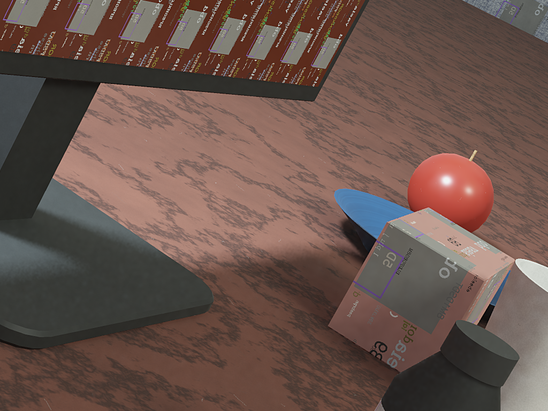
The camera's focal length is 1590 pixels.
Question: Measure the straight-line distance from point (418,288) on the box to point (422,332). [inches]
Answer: 1.1

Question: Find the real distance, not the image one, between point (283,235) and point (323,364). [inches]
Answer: 9.2

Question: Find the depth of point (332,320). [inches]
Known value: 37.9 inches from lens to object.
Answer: 37.9

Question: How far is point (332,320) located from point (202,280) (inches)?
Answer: 4.3

